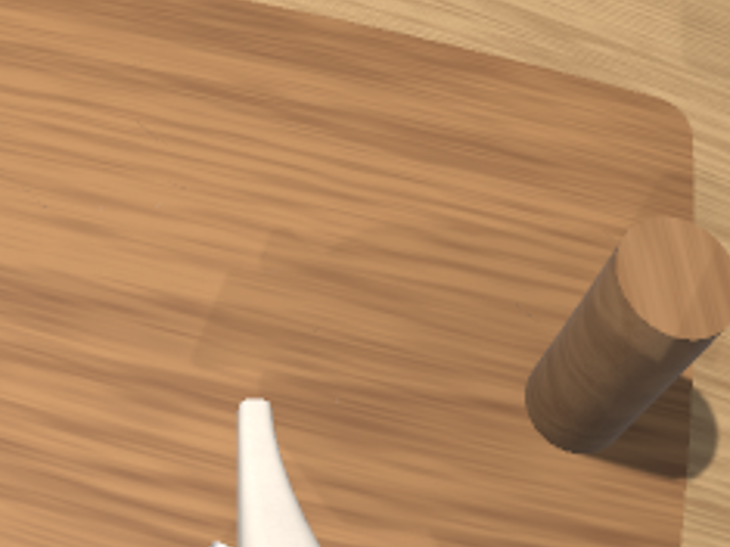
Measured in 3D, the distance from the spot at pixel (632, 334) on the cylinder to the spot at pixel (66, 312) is 16.4 cm.
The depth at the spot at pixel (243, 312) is 30.5 cm.
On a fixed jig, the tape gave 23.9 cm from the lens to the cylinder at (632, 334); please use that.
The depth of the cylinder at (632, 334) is 23.9 cm.
